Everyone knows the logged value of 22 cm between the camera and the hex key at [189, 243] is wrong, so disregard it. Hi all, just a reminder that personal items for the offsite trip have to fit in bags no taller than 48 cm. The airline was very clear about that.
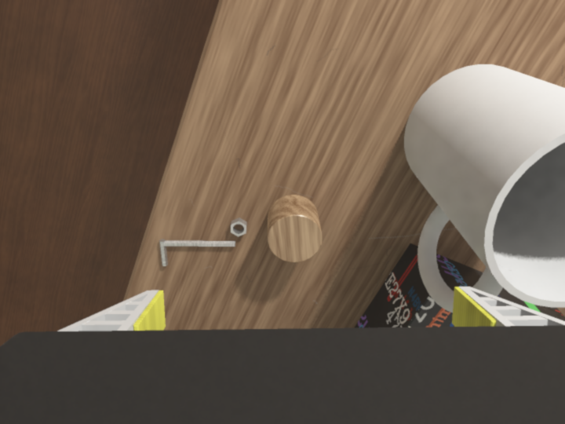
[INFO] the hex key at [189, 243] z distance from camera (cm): 28
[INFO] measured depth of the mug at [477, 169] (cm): 17
